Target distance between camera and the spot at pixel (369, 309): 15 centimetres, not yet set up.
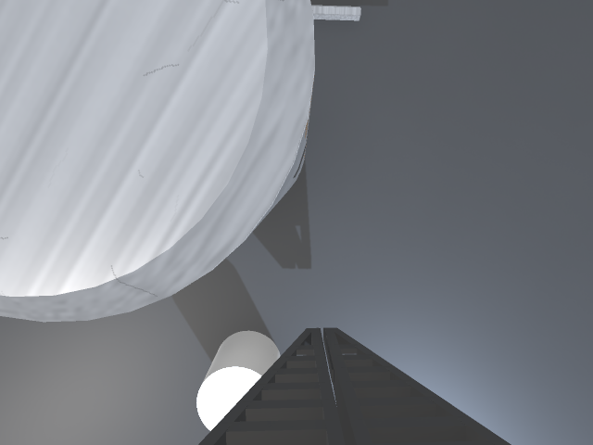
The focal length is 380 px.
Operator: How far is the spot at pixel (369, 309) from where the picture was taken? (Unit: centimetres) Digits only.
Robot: 17.3
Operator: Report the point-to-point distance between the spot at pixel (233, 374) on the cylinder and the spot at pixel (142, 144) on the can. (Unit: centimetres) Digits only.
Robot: 12.8
